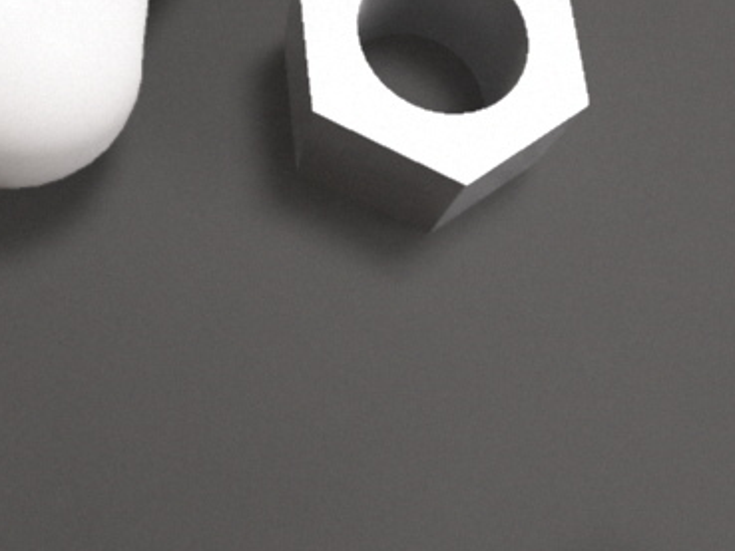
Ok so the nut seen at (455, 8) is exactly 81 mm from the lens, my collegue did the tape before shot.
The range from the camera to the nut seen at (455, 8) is 81 mm.
